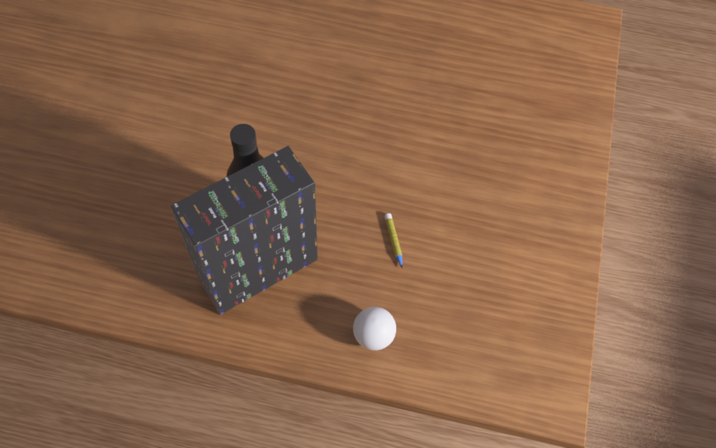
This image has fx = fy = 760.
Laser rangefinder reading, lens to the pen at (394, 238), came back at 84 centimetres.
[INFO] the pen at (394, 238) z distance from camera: 84 centimetres
